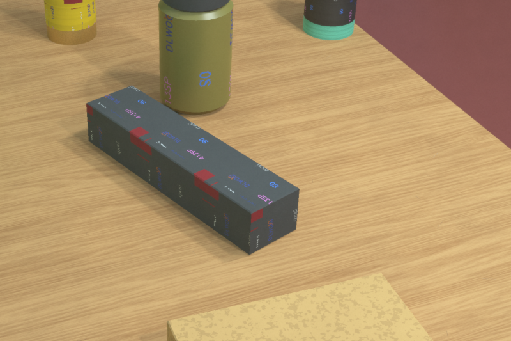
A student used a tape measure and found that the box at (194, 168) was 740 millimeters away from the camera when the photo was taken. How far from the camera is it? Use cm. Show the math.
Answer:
Distance = 74.0 cm (your figure)
So the depth is 74.0 cm.
